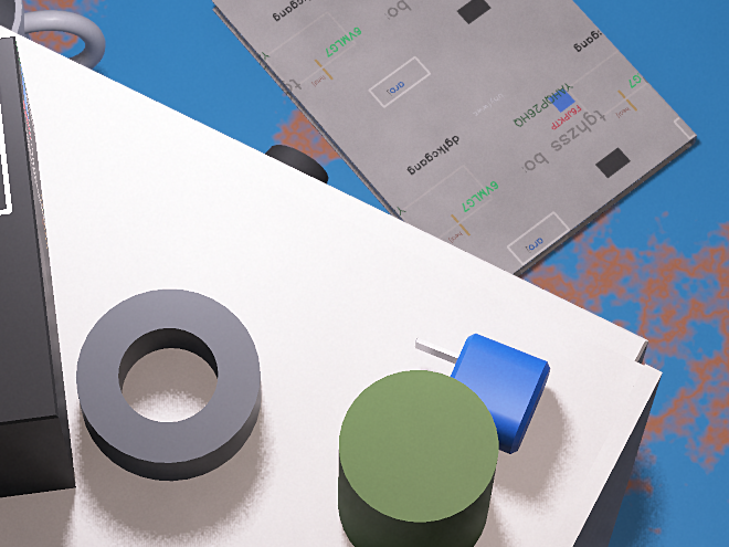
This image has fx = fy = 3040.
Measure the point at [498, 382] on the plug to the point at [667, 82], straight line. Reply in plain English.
Measured point to point, the point at [498, 382] on the plug and the point at [667, 82] are 57.9 centimeters apart.
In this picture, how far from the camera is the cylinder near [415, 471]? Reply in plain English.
Along the camera's viewing axis, the cylinder near [415, 471] is 92.1 centimeters out.
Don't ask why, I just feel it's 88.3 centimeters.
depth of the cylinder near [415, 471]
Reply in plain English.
The z-distance from the camera to the cylinder near [415, 471] is 92.1 centimeters.
